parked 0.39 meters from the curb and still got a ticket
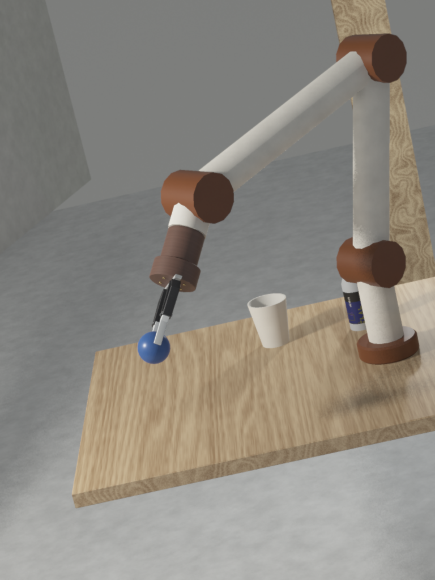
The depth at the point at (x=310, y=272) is 5.73 meters.
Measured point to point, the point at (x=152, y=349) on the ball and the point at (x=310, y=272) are 3.17 meters apart.
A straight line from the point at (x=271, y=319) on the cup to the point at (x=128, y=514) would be 1.14 meters long.
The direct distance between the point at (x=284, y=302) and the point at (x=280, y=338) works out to 0.08 meters.
